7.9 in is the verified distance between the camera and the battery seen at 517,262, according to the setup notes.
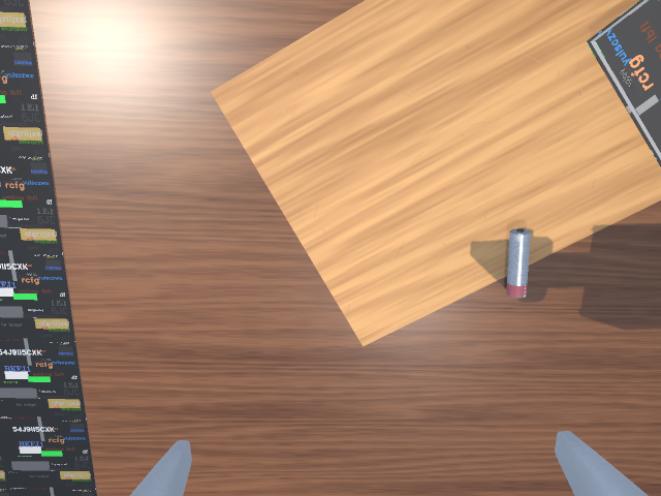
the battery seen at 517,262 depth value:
7.9 in
